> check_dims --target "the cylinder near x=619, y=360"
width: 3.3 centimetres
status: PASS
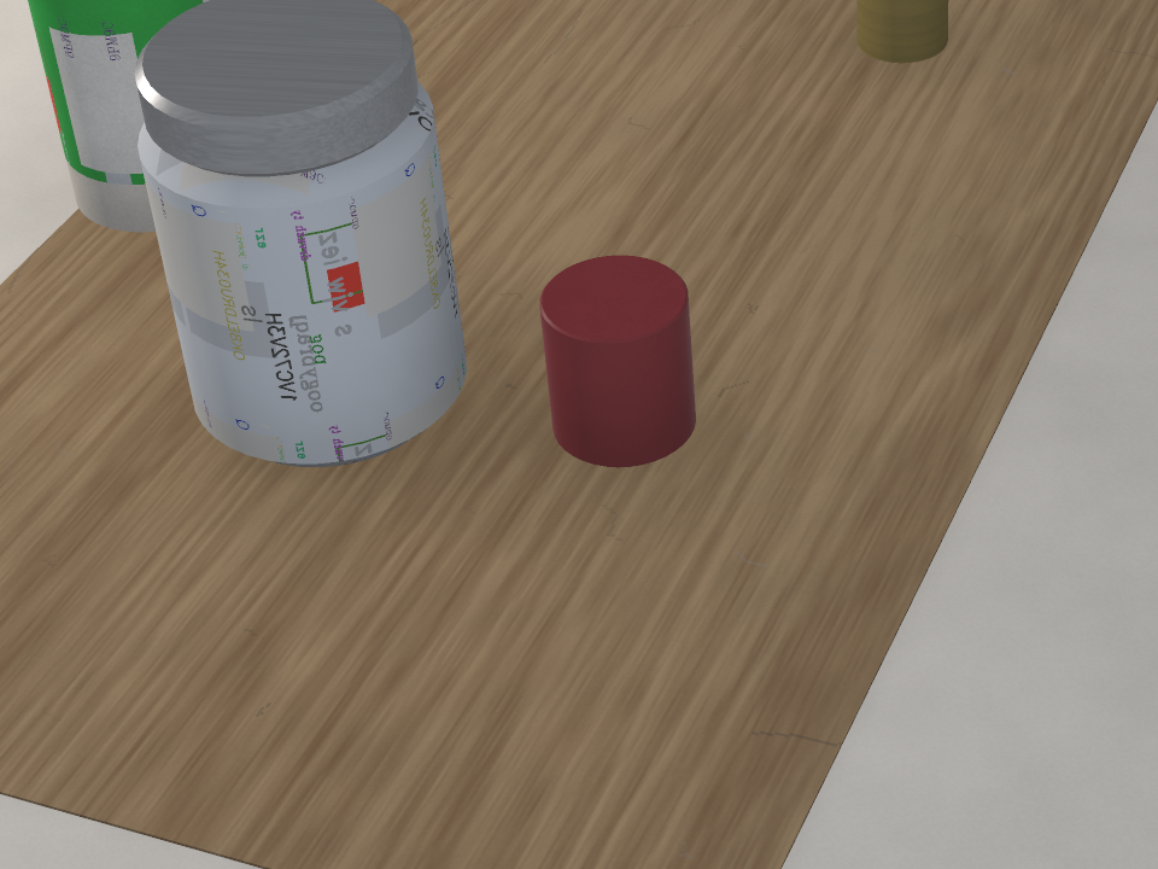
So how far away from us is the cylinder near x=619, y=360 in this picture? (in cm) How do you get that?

True size ≈ 3.3 cm (given)
Opposite edges: (547, 365), (691, 356)
Size in pixels = √((691 - 547)² + (365 - 356)²) = 144 px
Focal length ≈ 2580 px
Depth = focal length × true size / size in pixels = 2580 × 3.3 / 144 = 59.1 cm
